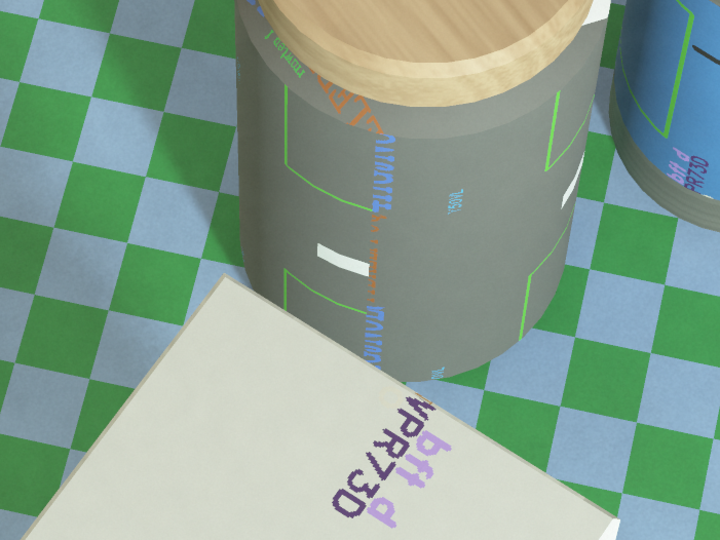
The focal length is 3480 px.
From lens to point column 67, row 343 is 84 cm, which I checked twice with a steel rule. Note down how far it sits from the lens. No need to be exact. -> 84 cm
